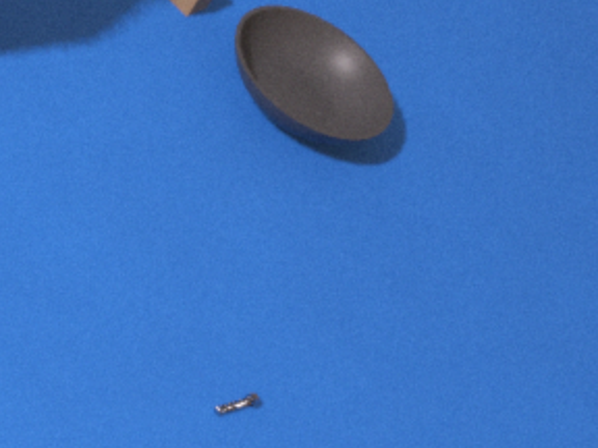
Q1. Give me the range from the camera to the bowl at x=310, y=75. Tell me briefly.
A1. Approximately 110.5 centimetres.

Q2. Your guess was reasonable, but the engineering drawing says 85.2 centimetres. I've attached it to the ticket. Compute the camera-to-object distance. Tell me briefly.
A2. That's 85.2 centimetres.

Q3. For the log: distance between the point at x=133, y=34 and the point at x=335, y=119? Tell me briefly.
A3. It comes to 10.3 centimetres.

